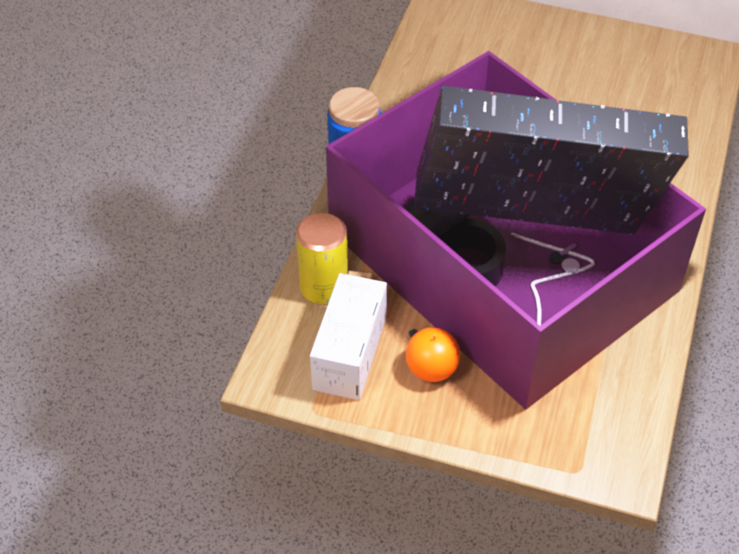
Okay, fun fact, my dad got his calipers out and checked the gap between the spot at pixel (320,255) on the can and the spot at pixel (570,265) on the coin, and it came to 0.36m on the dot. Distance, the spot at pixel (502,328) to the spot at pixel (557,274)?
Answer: 0.23m
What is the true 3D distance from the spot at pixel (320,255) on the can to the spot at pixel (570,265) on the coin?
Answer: The stated value is 0.36m.
